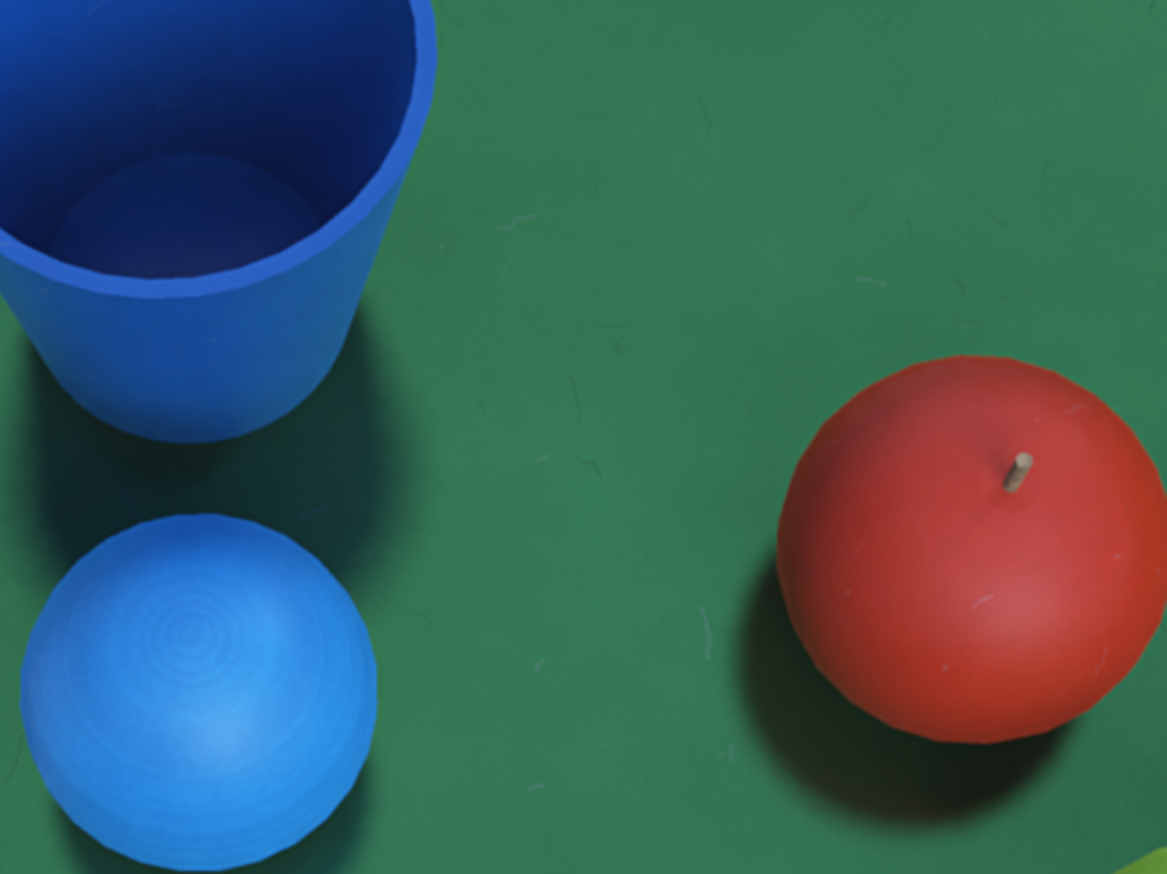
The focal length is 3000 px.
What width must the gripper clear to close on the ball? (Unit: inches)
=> Just about 2.2 inches.
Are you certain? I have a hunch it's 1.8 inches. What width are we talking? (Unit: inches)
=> I'd put it at 2.2 inches.
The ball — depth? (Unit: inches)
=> 17.7 inches or so.
